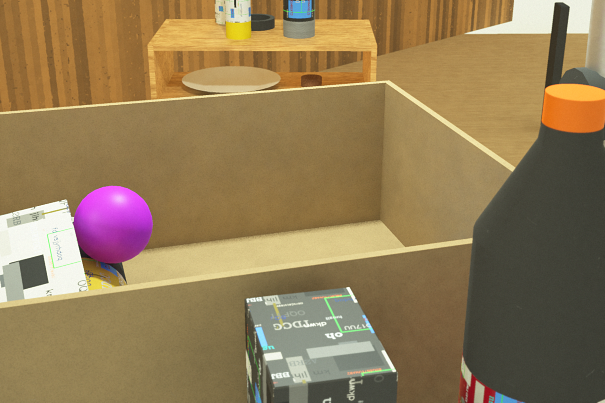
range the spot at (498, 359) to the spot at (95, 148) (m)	0.56
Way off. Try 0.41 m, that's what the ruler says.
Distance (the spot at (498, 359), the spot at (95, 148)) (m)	0.41
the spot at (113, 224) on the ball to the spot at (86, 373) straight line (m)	0.14
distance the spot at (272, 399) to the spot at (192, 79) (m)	1.33
